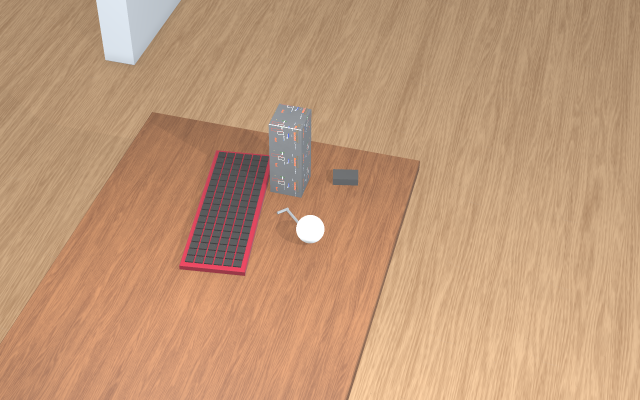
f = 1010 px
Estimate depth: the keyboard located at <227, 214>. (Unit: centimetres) 207 centimetres.
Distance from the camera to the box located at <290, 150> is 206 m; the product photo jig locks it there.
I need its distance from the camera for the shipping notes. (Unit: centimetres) About 206 centimetres, going by the photo. Is 206 m a typo?
